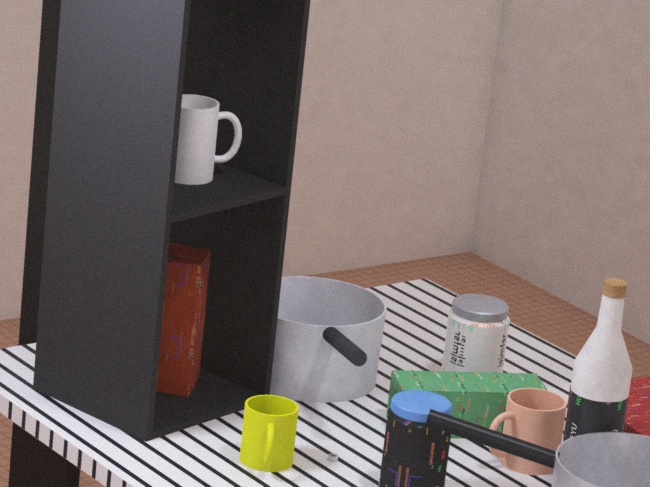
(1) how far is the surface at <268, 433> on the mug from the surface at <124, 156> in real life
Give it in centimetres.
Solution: 40 cm.
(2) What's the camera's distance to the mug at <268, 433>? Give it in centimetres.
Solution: 349 cm.
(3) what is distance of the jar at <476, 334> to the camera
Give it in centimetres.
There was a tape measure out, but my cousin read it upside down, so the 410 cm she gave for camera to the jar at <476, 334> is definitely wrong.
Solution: 382 cm.
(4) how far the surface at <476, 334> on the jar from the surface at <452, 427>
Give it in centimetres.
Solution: 44 cm.
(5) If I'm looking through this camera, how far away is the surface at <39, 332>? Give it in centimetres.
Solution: 369 cm.
